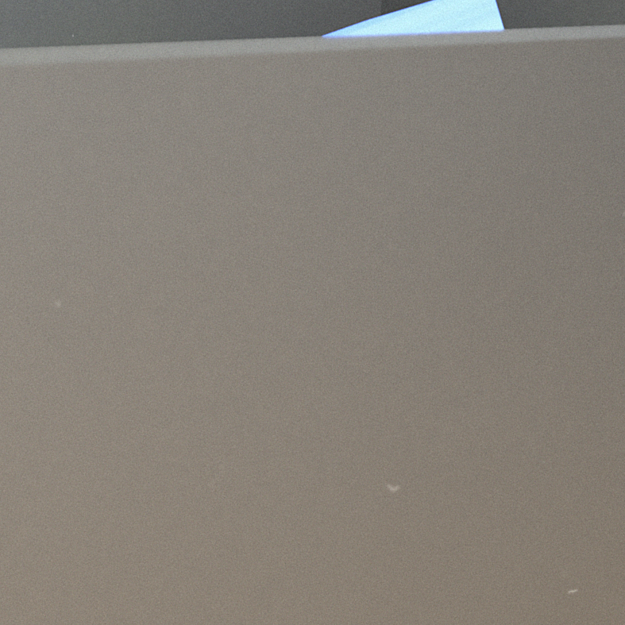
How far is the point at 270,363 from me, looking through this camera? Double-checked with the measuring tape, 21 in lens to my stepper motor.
6.7 in.
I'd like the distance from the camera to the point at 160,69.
5.8 in.
